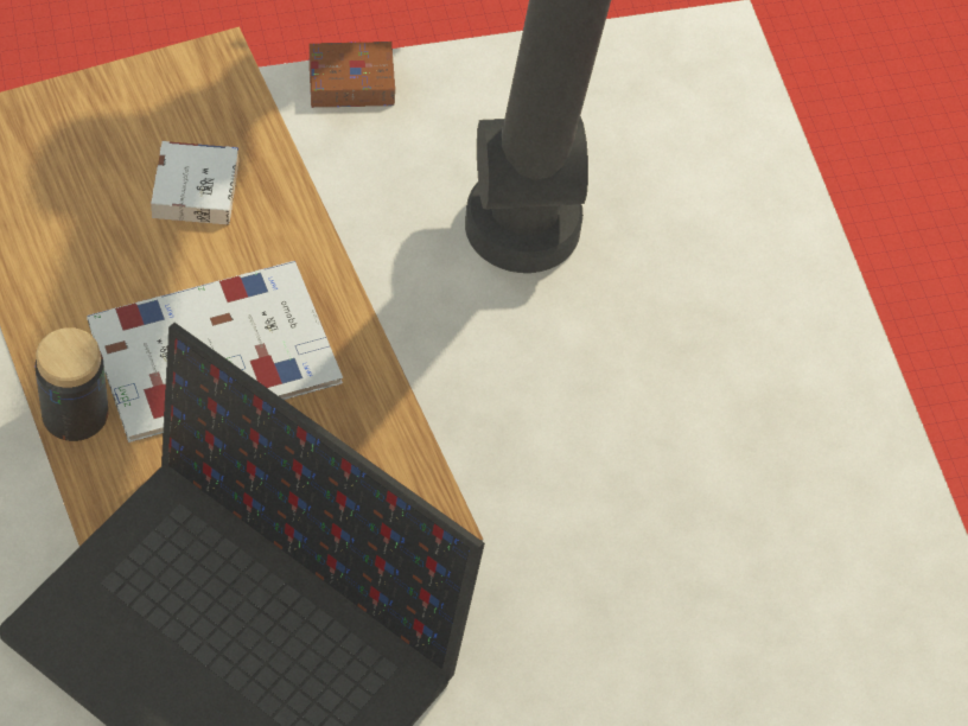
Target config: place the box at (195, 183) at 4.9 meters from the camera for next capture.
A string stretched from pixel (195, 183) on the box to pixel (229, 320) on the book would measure 0.17 meters.
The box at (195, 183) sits 2.49 meters from the camera.
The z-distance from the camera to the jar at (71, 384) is 2.25 meters.
